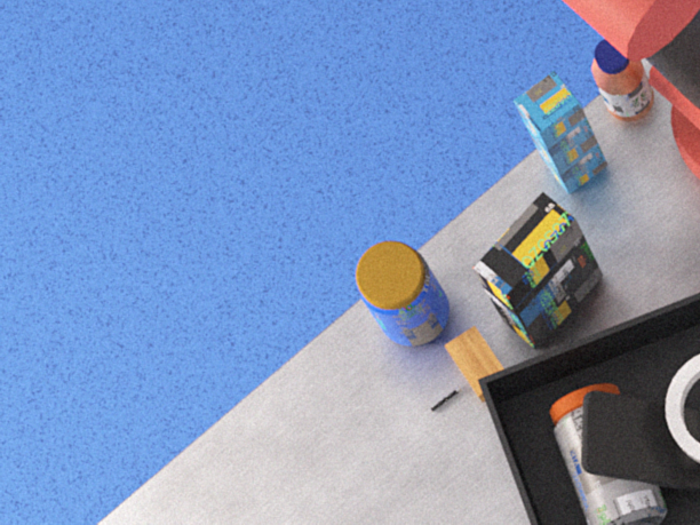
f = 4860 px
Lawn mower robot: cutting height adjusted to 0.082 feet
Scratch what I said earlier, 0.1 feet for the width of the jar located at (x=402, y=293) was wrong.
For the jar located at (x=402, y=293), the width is 0.2 feet.
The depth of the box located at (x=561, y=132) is 13.7 feet.
